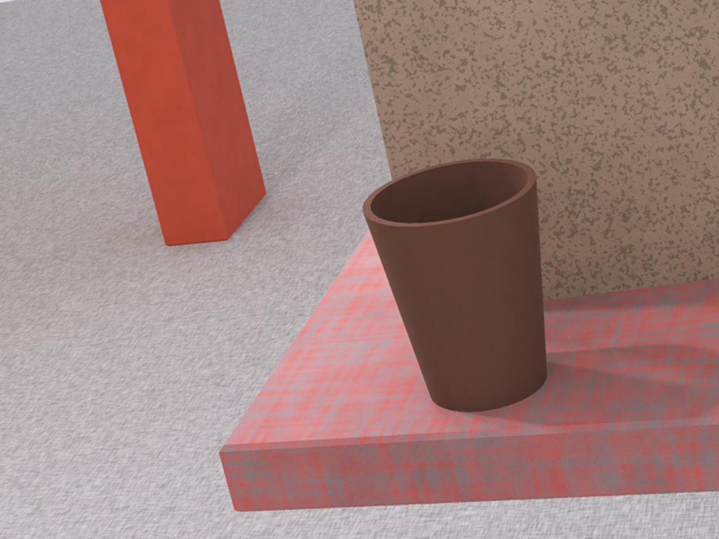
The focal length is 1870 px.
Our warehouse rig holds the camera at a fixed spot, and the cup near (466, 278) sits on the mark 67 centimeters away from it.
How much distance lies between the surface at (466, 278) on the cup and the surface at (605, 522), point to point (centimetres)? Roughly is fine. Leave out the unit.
164
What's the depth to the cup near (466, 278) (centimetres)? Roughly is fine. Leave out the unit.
67
